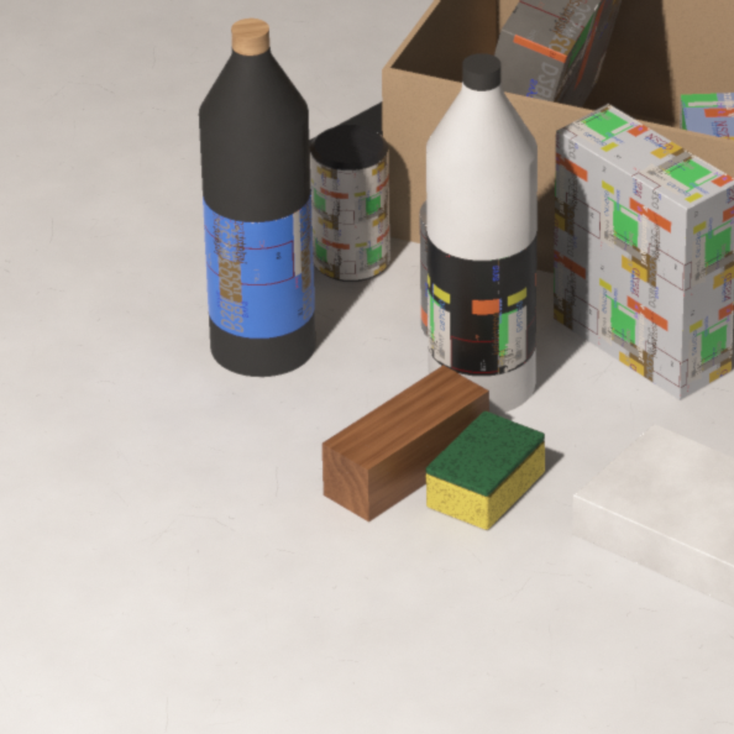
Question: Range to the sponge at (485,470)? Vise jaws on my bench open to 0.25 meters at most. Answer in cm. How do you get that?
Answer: Actual span: about 6.9 cm
Endpoints: (455, 439), (516, 500)
Span in pixels = sqrt((516 - 455)^2 + (500 - 439)^2) = 86 px
Focal length: about 4080 px
Distance from the camera = focal length * actual span / span in pixels = 4080 * 6.9 / 86 = 327.3 cm
